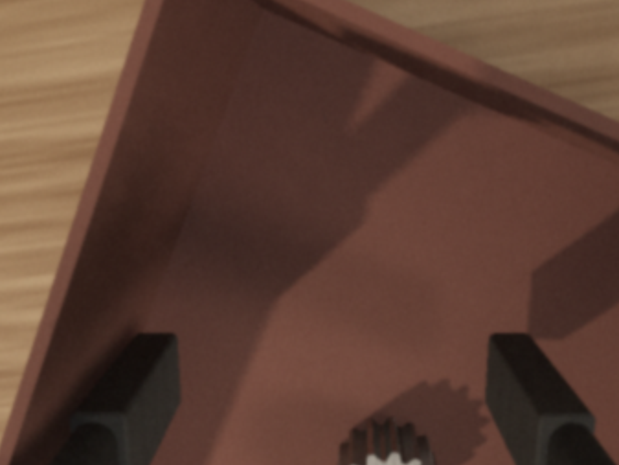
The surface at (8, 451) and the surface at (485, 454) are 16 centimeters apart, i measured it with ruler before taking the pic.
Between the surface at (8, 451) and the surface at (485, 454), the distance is 16 centimeters.
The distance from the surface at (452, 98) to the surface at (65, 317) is 13 centimeters.
